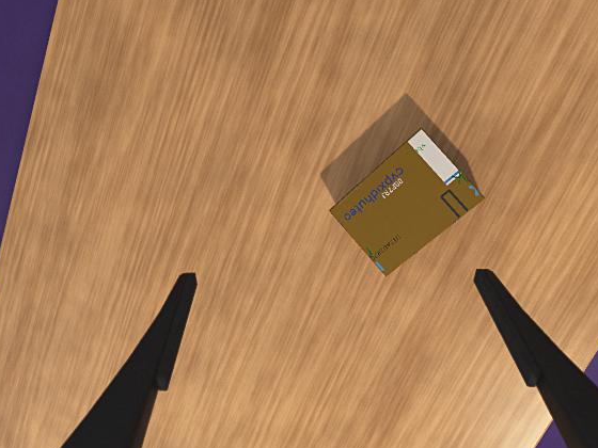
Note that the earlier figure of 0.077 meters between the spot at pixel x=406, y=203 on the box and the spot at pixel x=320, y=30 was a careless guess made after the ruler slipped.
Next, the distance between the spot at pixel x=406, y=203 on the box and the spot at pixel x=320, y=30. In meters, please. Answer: 0.15
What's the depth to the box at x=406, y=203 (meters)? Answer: 0.322
